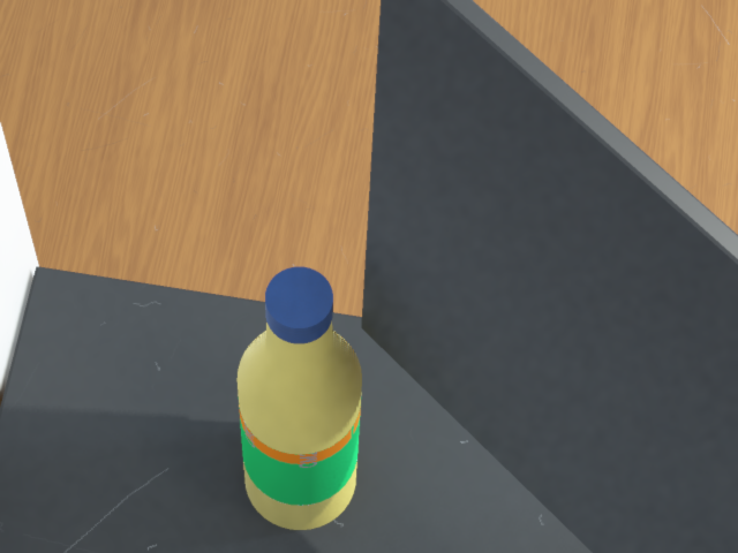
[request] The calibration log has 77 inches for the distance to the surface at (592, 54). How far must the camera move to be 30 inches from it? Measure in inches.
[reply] That would be 47 inches.
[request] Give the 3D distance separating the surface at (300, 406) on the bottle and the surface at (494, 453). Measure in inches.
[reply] I get 3.7 inches.
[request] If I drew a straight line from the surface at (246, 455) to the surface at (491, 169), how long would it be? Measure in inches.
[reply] 13.2 inches
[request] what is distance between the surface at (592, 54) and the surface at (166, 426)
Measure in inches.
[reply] 36.6 inches
